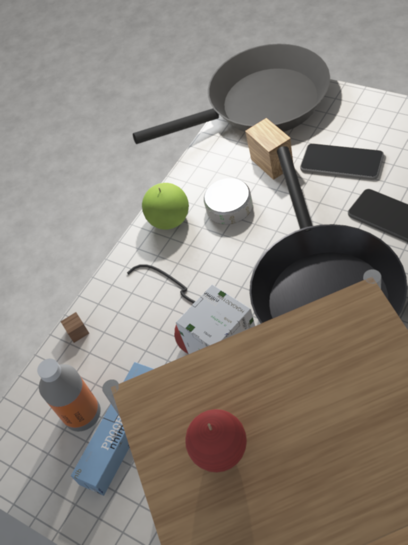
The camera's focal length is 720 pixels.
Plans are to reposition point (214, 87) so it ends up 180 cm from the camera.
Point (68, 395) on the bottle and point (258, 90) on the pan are 76 cm apart.
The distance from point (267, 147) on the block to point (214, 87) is 25 cm.
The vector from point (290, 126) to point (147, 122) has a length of 140 cm.
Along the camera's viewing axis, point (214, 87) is 144 cm out.
